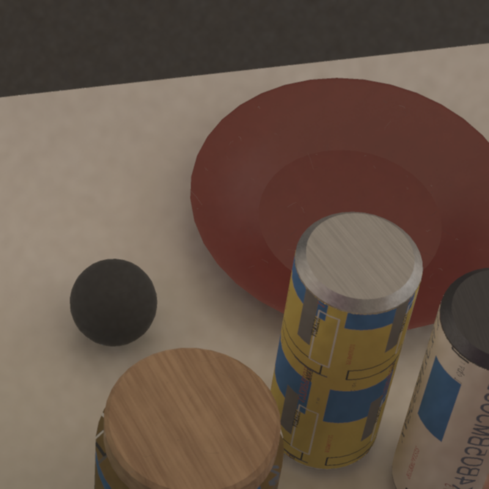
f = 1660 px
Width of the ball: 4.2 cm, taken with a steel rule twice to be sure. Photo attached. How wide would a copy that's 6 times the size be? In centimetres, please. 25.2 cm
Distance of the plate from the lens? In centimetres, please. Roughly 89.5 cm
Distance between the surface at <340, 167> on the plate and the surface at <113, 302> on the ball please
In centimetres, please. Roughly 17.3 cm
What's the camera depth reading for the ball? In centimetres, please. Roughly 79.5 cm
